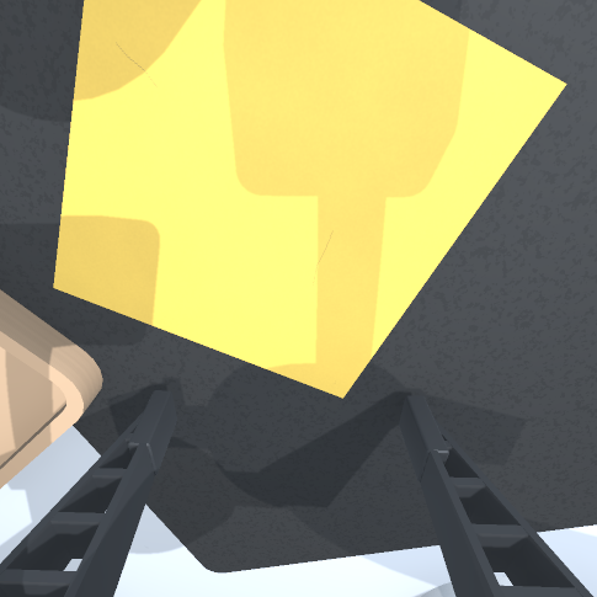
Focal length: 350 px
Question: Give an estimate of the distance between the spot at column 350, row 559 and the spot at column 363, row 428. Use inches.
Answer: 4.1 inches.

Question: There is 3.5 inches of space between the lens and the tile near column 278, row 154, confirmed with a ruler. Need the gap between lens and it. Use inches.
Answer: 3.5 inches.

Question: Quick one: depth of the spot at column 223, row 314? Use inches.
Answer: 4.4 inches.

